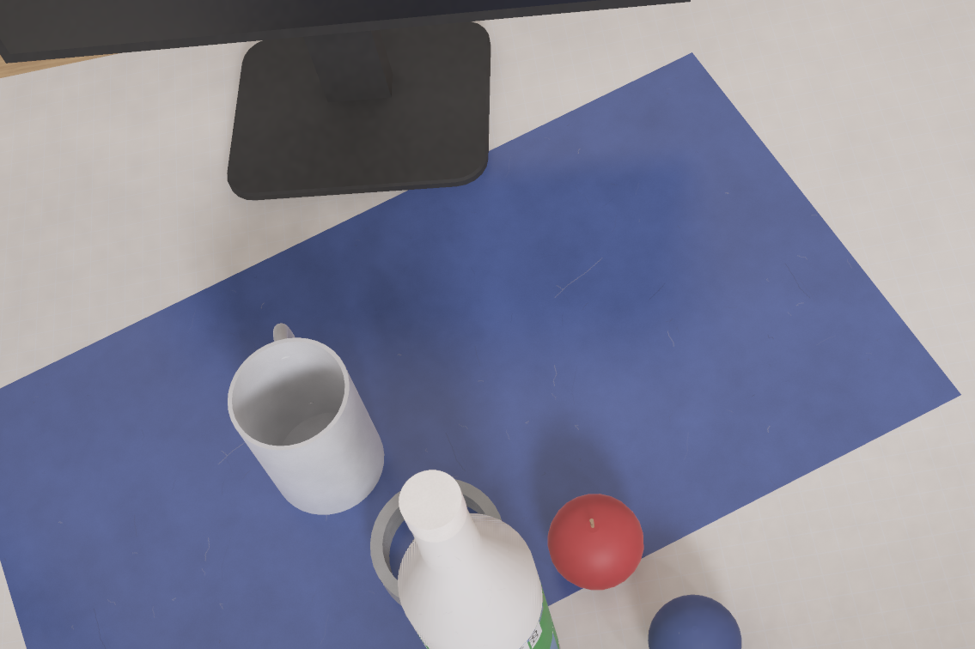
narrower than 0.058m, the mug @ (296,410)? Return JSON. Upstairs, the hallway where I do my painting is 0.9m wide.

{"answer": false}

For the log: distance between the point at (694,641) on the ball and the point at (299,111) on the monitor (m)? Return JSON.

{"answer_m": 0.565}

